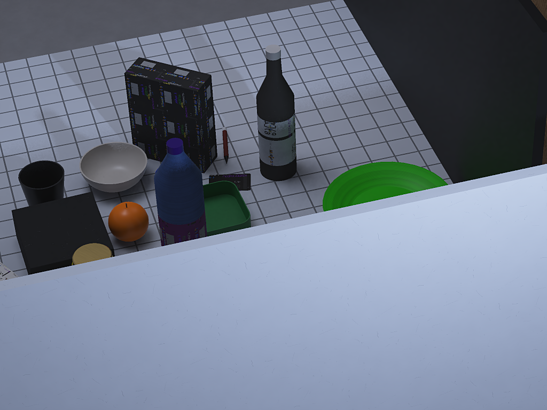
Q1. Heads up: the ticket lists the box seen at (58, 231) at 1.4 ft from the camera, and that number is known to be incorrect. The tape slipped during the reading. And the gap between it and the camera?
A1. 9.9 ft

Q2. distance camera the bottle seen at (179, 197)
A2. 9.3 ft

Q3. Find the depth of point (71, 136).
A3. 11 ft

